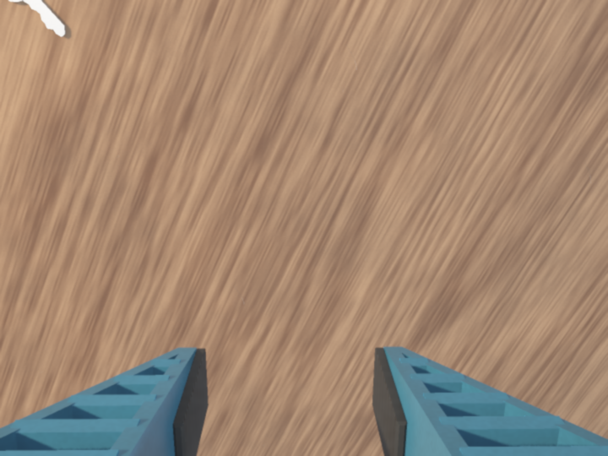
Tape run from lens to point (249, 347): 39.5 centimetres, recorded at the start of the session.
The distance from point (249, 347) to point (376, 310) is 9.2 centimetres.
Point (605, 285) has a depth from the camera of 39 centimetres.
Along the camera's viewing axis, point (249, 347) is 39.5 centimetres out.
